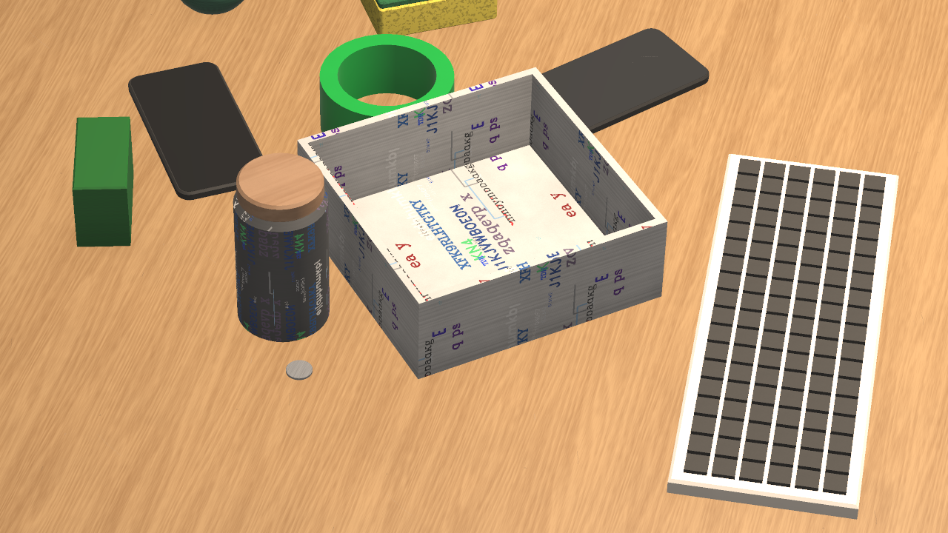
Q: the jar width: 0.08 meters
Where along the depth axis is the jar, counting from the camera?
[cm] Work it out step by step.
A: Real span = 8.0 cm (your figure)
Edges: (234, 248), (328, 247)
Apparent span = √((328 - 234)² + (248 - 247)²) = 94 px
Focal length ≈ 3160 px
Distance = focal length × real span / apparent span = 3160 × 8.0 / 94 = 268.9 cm
